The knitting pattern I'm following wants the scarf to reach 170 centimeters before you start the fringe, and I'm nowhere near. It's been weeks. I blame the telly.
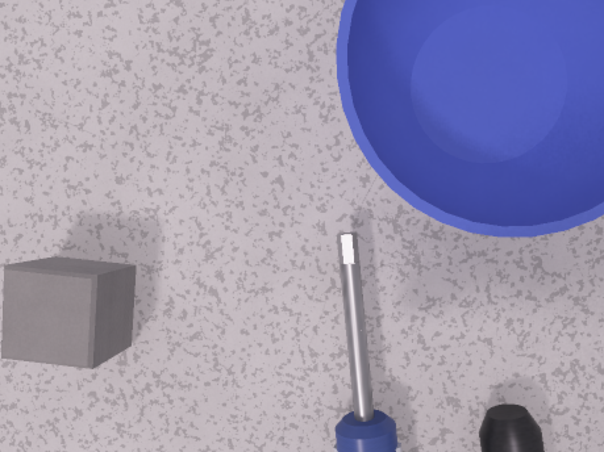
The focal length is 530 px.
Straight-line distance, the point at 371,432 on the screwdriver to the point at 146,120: 13 centimeters.
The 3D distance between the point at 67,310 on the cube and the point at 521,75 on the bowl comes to 16 centimeters.
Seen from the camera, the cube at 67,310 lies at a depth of 17 centimeters.
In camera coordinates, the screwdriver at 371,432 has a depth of 17 centimeters.
